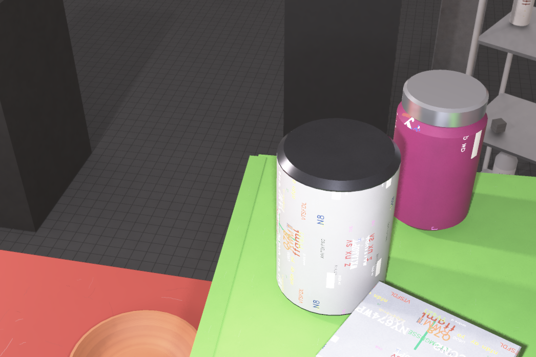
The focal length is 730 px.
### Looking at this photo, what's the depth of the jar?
487 millimeters

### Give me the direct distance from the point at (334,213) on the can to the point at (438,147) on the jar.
113 millimeters

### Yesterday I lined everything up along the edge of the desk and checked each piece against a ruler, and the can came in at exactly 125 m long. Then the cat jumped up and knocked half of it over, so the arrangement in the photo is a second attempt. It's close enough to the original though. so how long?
I think there's been a mix-up: it looks like 125 millimeters, not 125 m.

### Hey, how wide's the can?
71 millimeters

